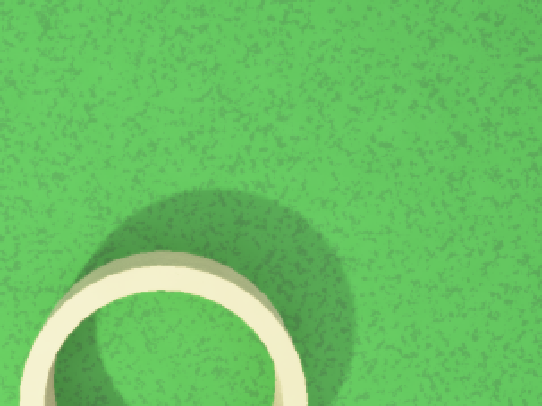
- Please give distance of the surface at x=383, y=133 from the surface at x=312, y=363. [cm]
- roughly 8.2 cm
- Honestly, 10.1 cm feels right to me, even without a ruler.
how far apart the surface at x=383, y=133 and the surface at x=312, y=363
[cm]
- roughly 8.2 cm
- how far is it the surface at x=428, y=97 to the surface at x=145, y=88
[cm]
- roughly 9.3 cm
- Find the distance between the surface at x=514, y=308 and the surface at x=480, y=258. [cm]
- roughly 2.1 cm
